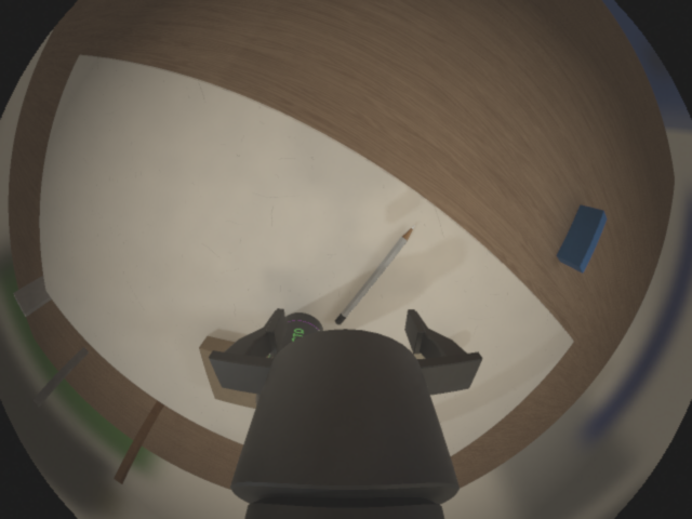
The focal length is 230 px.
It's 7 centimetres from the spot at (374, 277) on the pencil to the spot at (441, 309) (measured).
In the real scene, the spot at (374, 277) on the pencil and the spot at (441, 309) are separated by 7 centimetres, point to point.
